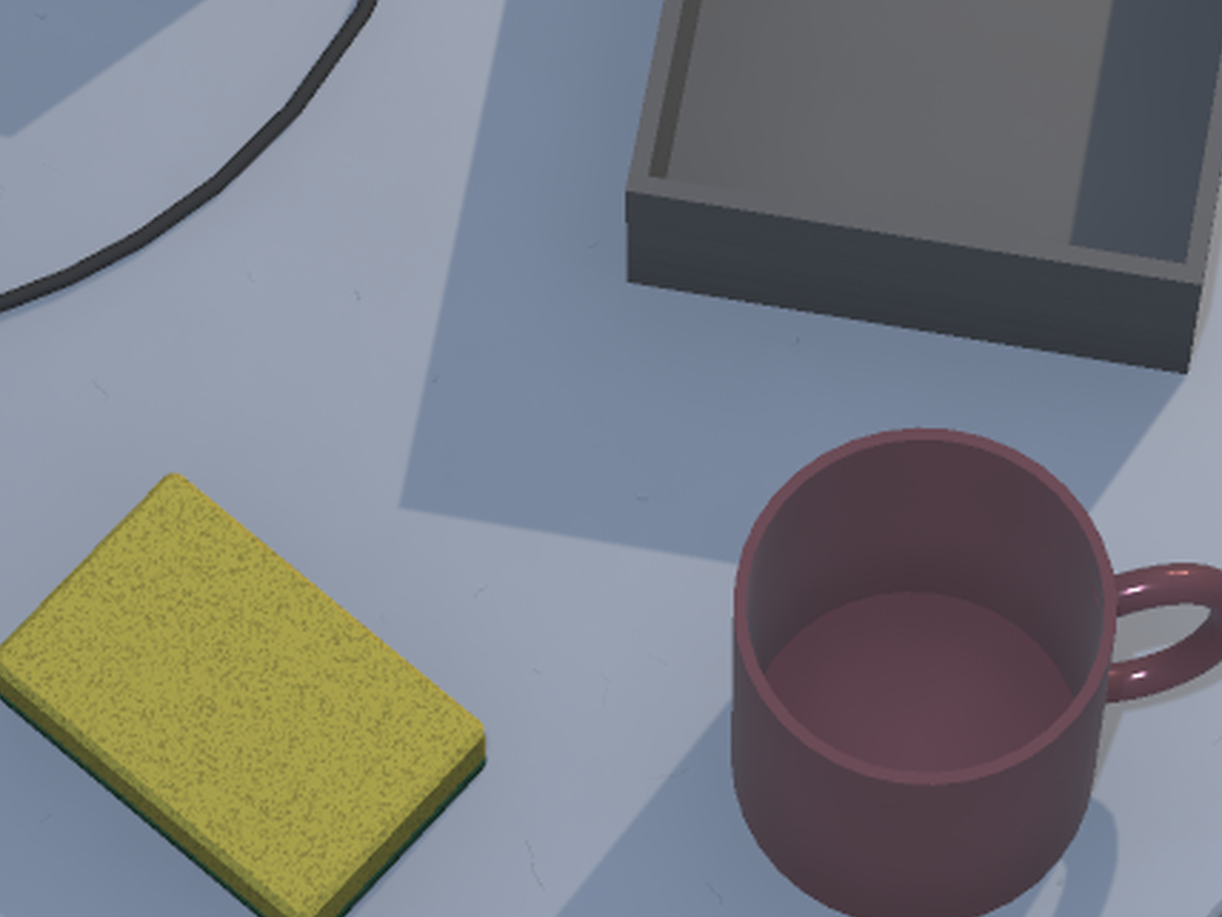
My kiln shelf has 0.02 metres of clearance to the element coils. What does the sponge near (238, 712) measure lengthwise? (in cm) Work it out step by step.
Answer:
Distance ≈ 178.3 cm
Edge pixels: (75, 572), (405, 850)
Size in the image = sqrt((405 - 75)^2 + (850 - 572)^2) = 431 px
Focal length ≈ 7280 px
True size = distance * size in the image / focal length = 178.3 * 431 / 7280 = 10.6 cm
